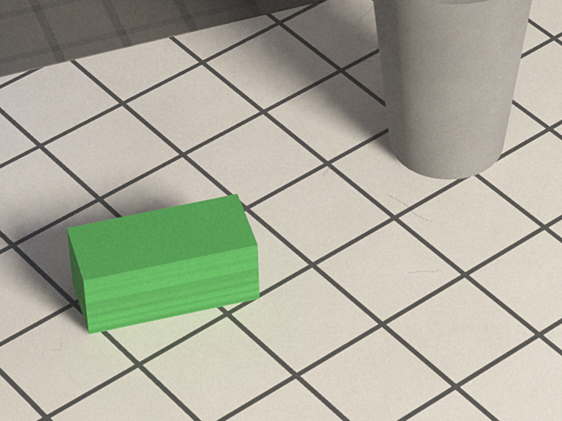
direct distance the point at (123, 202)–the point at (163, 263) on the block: 8 centimetres
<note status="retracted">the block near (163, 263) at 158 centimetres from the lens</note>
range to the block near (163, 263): 101 centimetres
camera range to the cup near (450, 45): 103 centimetres
